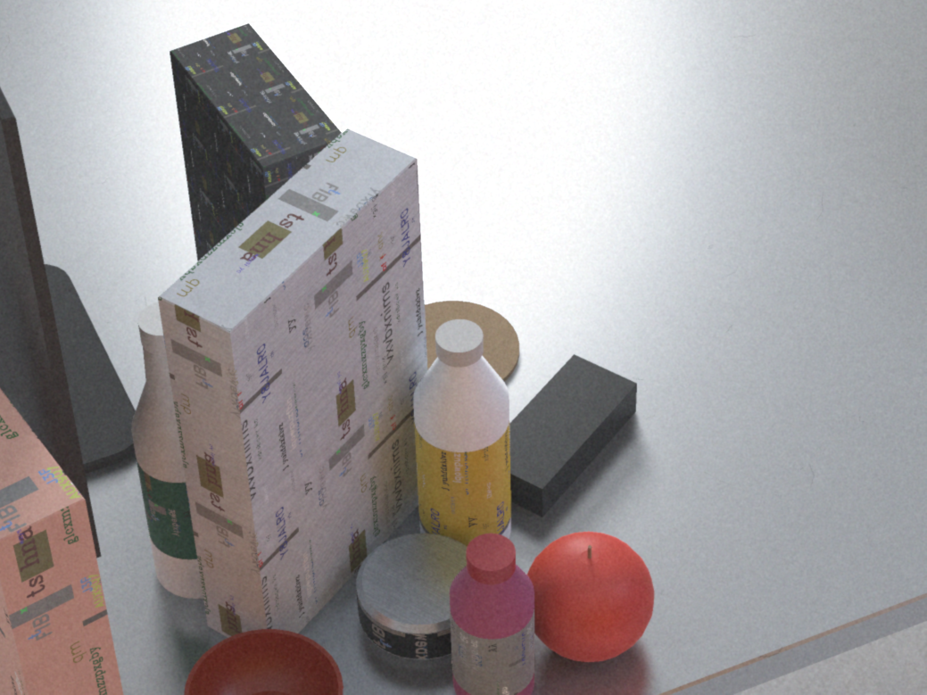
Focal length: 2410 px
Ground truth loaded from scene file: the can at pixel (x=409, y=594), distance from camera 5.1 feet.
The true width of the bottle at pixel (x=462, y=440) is 0.2 feet.
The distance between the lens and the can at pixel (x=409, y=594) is 5.1 feet.
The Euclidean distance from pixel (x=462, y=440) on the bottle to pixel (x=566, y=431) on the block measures 0.5 feet.
